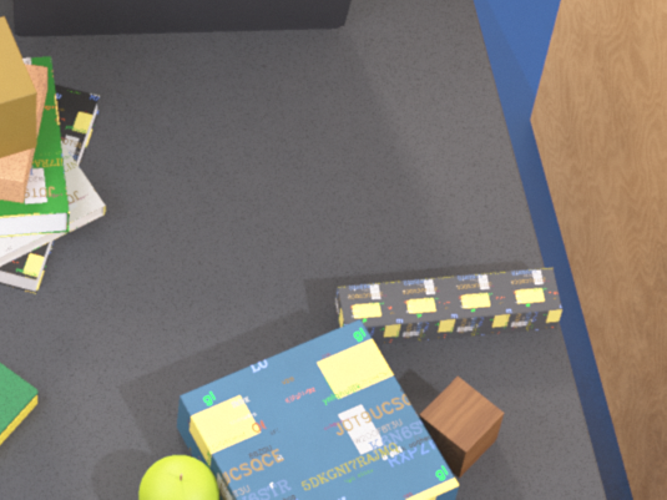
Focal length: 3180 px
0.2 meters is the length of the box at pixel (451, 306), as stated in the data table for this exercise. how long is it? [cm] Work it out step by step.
Physical size: about 20.0 cm (given)
So the length is 20.0 cm.
